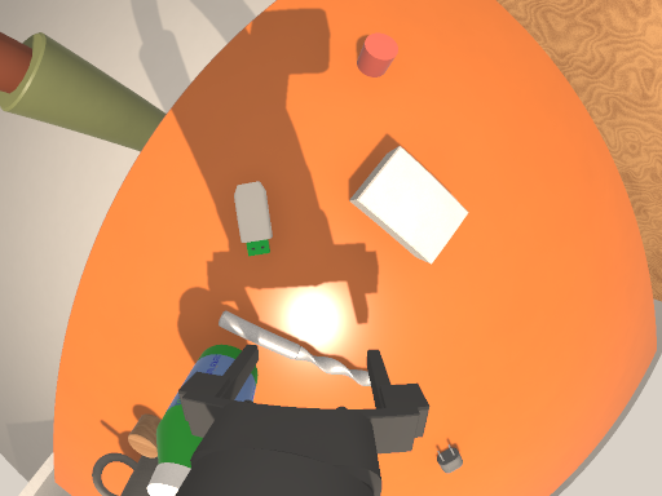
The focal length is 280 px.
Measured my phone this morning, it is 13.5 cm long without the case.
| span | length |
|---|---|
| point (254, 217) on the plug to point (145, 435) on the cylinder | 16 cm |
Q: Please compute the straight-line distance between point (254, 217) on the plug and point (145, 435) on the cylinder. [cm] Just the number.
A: 16
